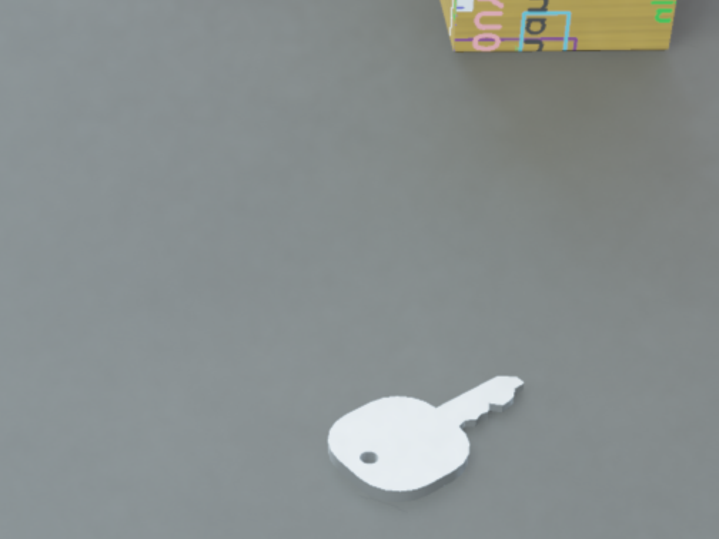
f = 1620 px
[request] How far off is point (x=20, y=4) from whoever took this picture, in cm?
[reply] About 50 centimetres from the camera.
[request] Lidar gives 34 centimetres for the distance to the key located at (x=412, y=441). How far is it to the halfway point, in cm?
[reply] It works out to 17 centimetres.
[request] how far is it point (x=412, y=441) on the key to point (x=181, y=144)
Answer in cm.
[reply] 14 centimetres
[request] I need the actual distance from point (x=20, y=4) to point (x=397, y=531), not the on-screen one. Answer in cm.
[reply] I get 25 centimetres.
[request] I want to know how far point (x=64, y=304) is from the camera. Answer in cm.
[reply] It's 38 centimetres away.
